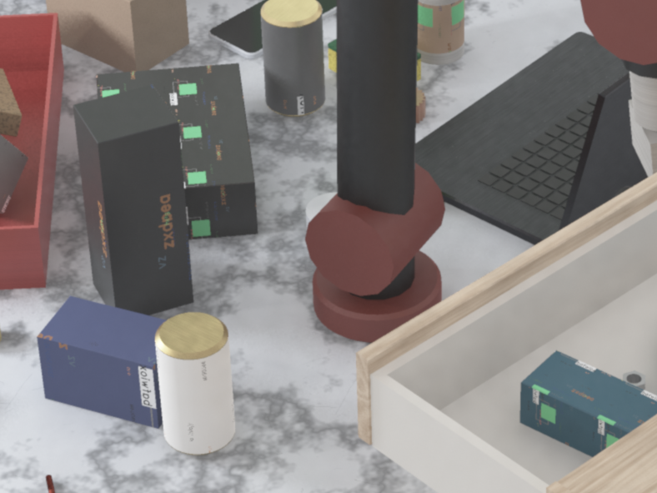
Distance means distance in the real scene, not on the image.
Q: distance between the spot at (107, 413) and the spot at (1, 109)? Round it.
42 cm.

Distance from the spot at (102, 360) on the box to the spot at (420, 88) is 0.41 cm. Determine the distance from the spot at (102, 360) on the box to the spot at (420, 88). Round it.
I think there's been a mix-up: it looks like 63 cm, not 0.41 cm.

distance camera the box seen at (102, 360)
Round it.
228 cm.

